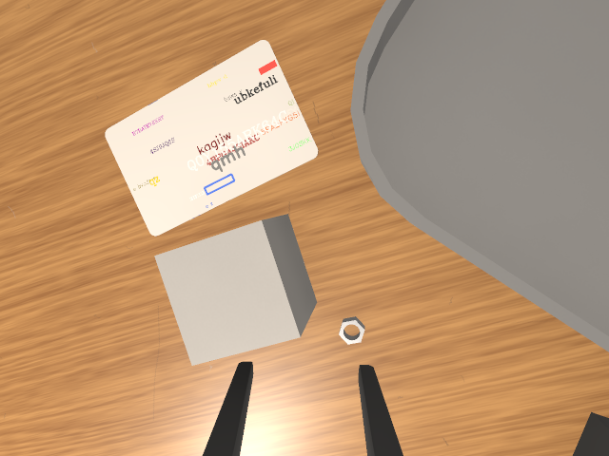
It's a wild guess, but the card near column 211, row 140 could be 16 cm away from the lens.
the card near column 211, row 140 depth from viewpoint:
16.3 cm
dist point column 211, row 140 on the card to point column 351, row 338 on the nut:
10.5 cm
